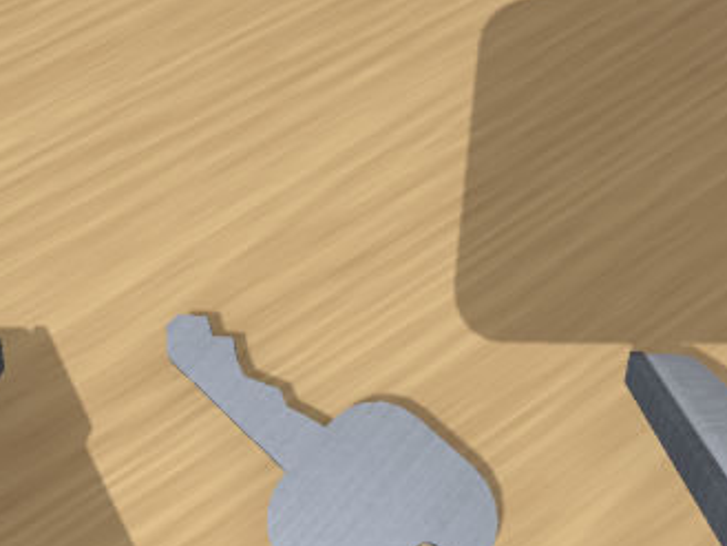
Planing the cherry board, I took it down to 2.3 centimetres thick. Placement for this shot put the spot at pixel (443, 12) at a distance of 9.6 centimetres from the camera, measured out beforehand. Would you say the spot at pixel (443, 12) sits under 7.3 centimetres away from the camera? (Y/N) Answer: N
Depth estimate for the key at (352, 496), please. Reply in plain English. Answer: The depth is 7.4 centimetres.
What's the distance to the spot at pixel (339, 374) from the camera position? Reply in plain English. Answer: 8.1 centimetres from the camera.
